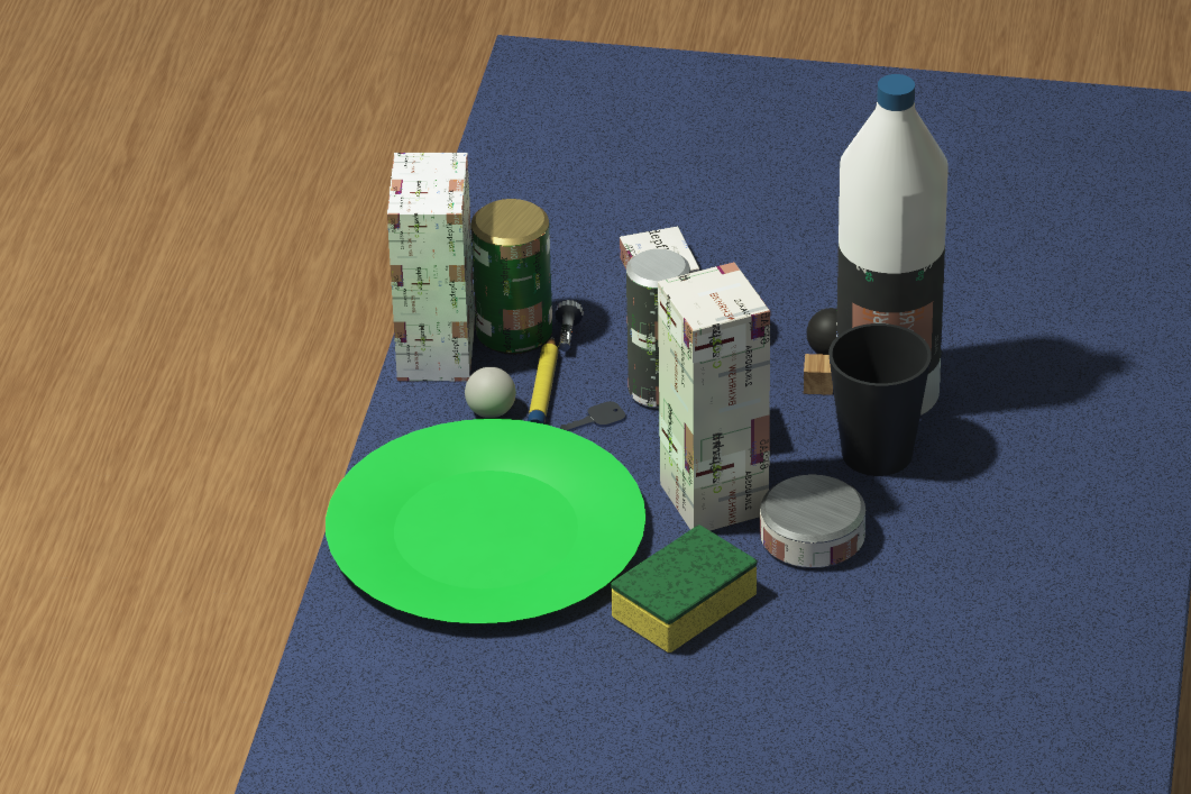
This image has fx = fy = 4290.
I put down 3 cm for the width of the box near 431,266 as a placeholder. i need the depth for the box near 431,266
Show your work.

Physical span: about 6.7 cm
Edges: (390, 268), (471, 264)
Apparent span = sqrt((471 - 390)^2 + (268 - 264)^2) = 81 px
Depth = focal length * physical span / apparent span = 4290 * 6.7 / 81 = 354.9 cm
